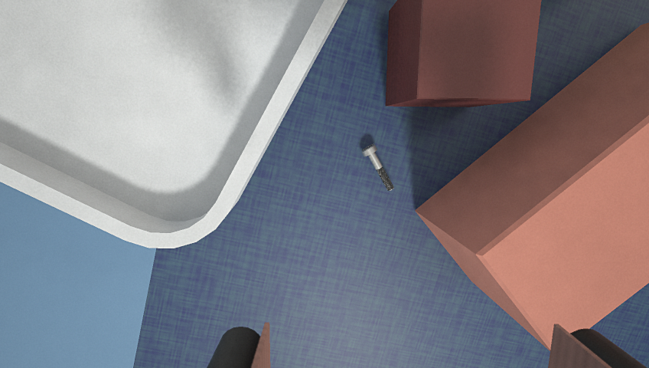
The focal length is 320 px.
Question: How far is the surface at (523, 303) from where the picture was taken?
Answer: 114 millimetres

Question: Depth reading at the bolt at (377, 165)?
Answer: 158 millimetres

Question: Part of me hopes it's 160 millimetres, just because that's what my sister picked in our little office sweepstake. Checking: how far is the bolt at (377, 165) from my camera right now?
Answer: 158 millimetres

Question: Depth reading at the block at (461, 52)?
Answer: 114 millimetres

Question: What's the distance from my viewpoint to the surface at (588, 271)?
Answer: 114 millimetres

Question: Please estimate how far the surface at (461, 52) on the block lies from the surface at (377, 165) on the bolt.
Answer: 62 millimetres

